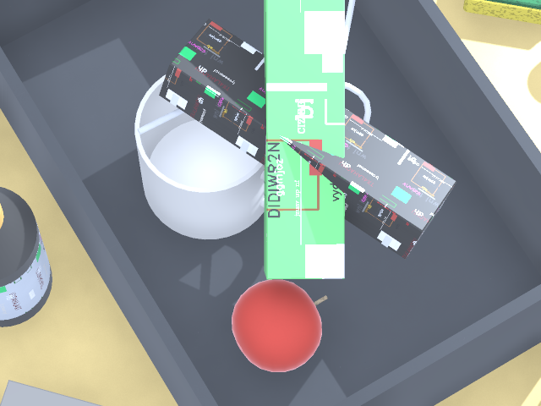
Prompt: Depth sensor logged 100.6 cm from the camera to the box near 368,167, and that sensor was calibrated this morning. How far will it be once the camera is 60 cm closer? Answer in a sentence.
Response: Going by the figure you gave, it's 40.6 cm.

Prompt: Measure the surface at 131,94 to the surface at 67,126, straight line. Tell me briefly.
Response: Straight line: 4.4 cm.

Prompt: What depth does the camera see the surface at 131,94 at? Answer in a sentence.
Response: That's 113.6 cm.

